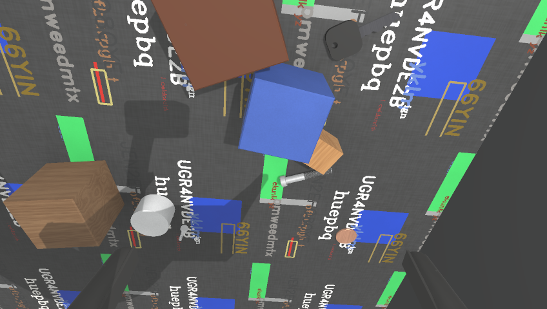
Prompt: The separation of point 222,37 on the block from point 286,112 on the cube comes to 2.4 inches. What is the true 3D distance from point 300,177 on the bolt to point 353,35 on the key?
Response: Roughly 5.2 inches

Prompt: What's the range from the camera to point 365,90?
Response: Roughly 9.5 inches

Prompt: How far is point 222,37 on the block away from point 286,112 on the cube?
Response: 2.4 inches

